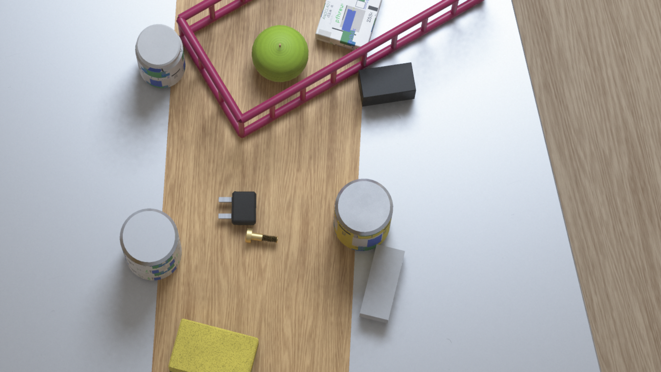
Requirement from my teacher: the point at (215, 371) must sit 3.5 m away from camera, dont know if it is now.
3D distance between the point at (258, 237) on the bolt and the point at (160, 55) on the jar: 0.3 m
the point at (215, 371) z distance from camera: 3.3 m
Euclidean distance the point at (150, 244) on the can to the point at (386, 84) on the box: 0.4 m
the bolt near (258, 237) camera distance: 3.3 m
